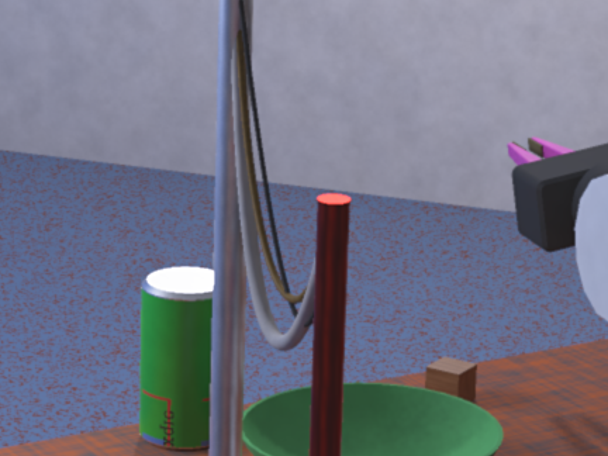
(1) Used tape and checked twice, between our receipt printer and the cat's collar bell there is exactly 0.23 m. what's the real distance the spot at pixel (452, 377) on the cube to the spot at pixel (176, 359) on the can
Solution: 0.24 m
